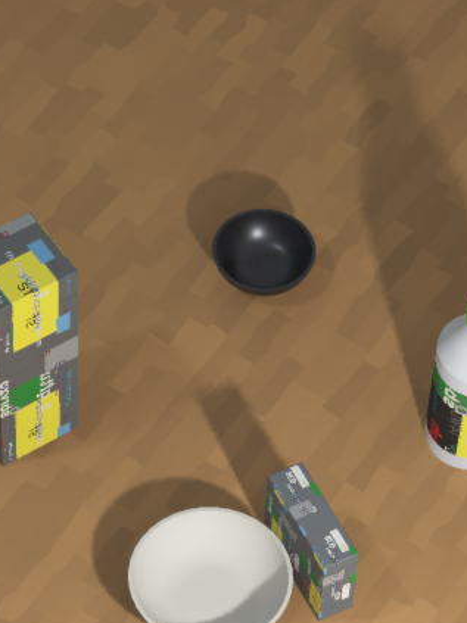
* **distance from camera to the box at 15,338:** 7.7 ft
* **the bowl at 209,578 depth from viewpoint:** 7.9 ft
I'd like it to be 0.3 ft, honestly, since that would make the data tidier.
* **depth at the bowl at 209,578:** 7.9 ft
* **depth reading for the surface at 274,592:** 7.9 ft
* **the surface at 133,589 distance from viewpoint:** 7.8 ft
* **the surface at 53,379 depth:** 8 ft
